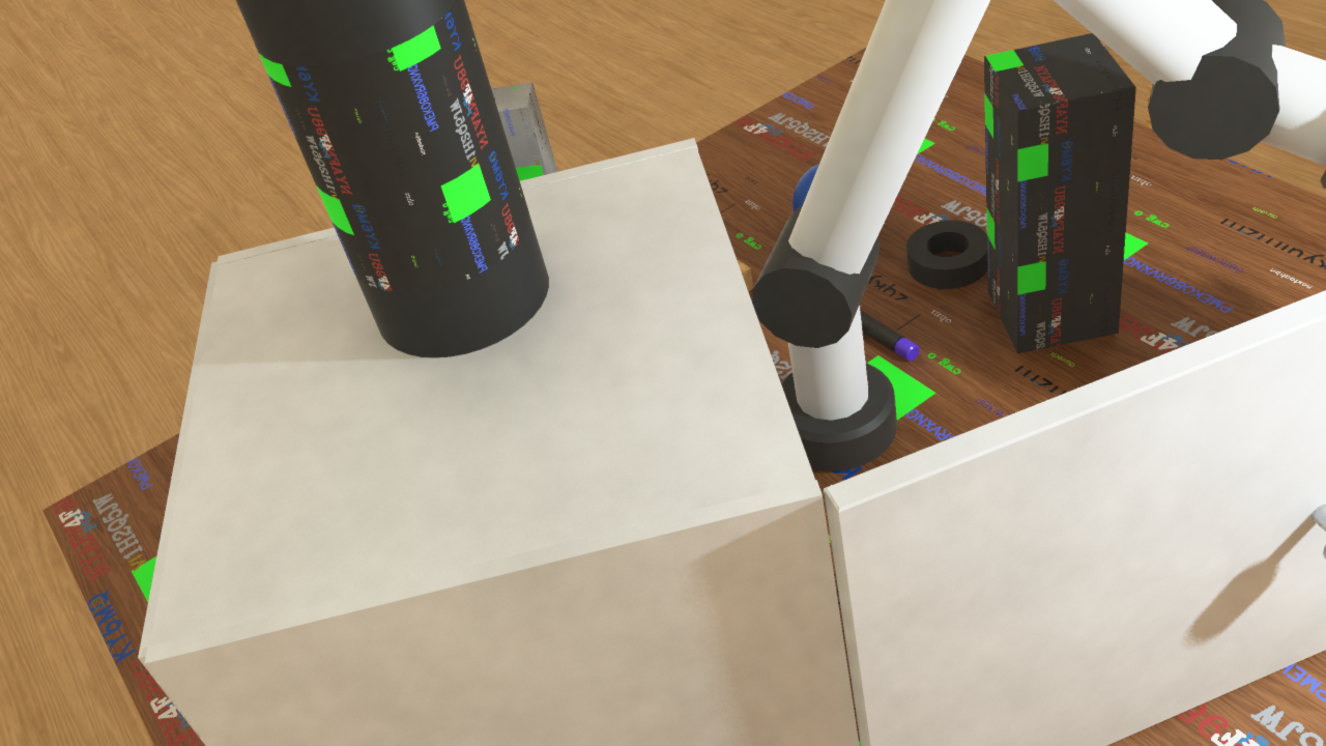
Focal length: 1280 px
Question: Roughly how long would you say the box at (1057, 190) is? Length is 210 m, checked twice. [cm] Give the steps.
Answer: 210 m can't be right, so I'll go by the picture.
Distance ≈ 86.3 cm
Edges: (1059, 41), (1064, 343)
Size in pixels = √((1064 − 1059)² + (343 − 41)²) = 302 px
Actual size = distance × size in pixels / focal length = 86.3 × 302 / 1280 = 20.4 cm
